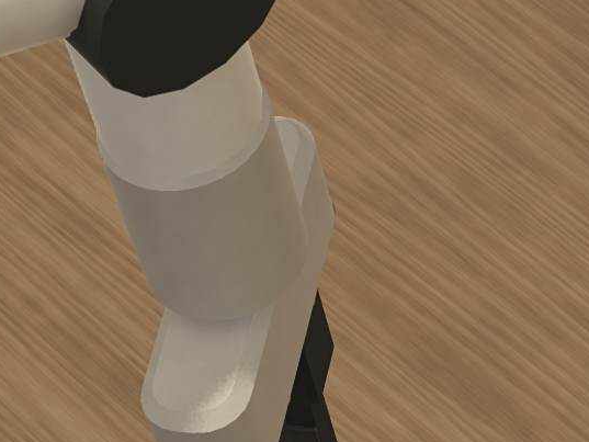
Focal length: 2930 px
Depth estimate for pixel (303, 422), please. 88.3 centimetres
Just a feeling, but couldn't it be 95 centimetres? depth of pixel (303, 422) 88.3 centimetres
